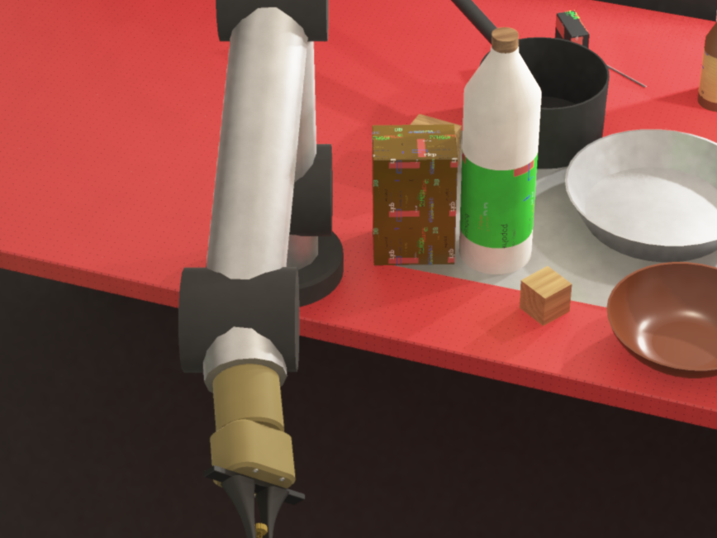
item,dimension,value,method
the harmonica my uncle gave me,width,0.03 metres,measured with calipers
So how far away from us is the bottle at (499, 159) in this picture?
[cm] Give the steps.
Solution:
Real size ≈ 8.6 cm
Edges: (462, 149), (537, 152)
Size in the image = √((537 − 462)² + (152 − 149)²) = 75 px
Focal length ≈ 1860 px
Depth = focal length × real size / size in the image = 1860 × 8.6 / 75 = 213.3 cm
